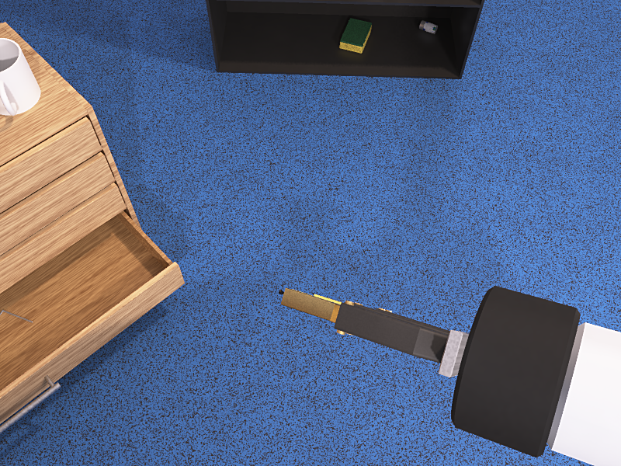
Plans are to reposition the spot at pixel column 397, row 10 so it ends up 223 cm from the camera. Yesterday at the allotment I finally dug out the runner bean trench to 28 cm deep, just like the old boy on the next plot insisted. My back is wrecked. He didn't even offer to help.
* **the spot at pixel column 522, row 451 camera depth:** 29 cm
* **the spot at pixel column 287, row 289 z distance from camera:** 34 cm
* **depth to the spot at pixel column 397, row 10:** 189 cm
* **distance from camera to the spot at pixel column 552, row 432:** 28 cm
